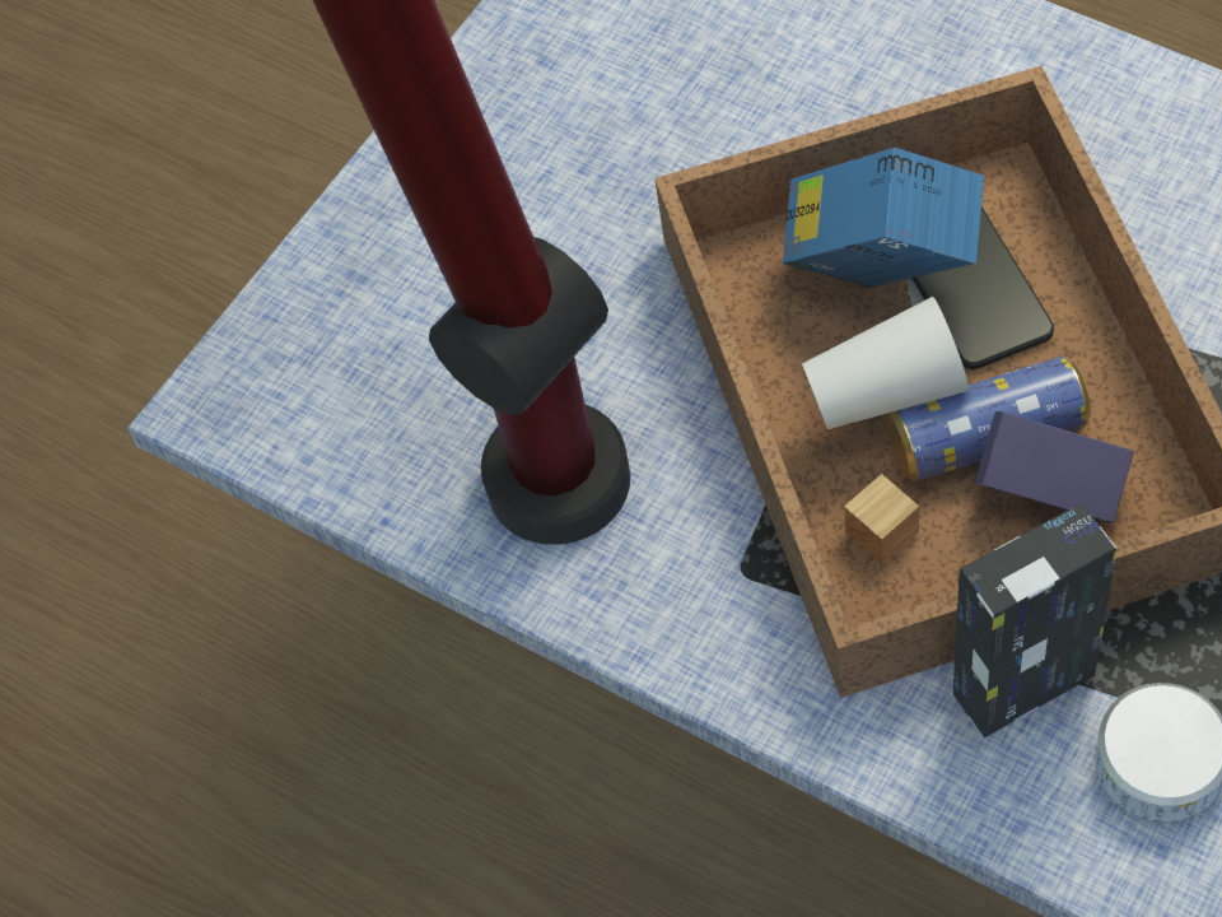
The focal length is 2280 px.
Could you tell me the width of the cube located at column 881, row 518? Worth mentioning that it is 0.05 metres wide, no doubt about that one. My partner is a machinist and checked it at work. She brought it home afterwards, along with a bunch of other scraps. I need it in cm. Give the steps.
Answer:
Real size = 5.0 cm (your figure)
So the width is 5.0 cm.
